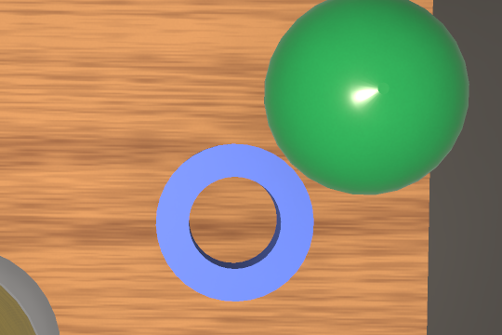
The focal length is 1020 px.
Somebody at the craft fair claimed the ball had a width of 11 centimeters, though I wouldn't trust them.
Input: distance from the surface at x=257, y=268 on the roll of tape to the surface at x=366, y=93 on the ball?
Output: 8.1 centimeters
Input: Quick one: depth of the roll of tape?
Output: 35.5 centimeters
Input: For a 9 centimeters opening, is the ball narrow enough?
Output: Yes
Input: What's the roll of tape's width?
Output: 5.4 centimeters
